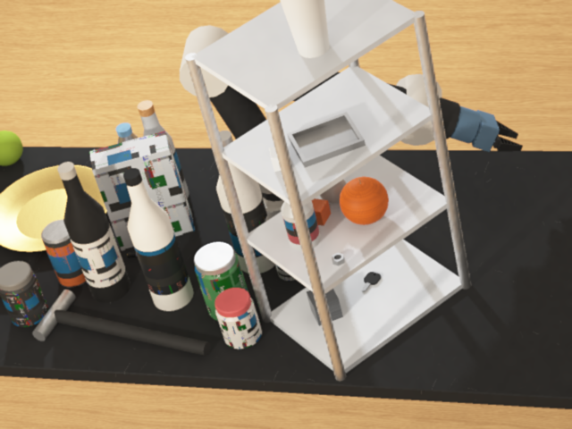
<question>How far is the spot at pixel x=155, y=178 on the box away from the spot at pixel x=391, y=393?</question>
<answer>0.64 m.</answer>
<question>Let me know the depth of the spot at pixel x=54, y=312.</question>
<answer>2.99 m.</answer>
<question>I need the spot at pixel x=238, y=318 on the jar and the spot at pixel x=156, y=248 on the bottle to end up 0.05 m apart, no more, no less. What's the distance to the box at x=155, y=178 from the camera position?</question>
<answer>3.02 m.</answer>
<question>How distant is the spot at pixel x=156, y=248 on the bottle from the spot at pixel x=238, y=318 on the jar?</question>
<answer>0.2 m.</answer>
